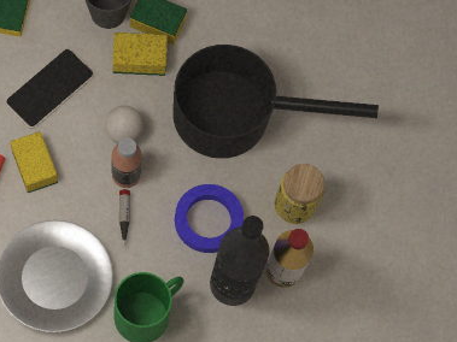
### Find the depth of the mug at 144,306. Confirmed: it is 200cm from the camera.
That's 200cm.

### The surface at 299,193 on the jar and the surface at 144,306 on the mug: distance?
I get 31cm.

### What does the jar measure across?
7cm

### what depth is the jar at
The camera is 194cm from the jar.

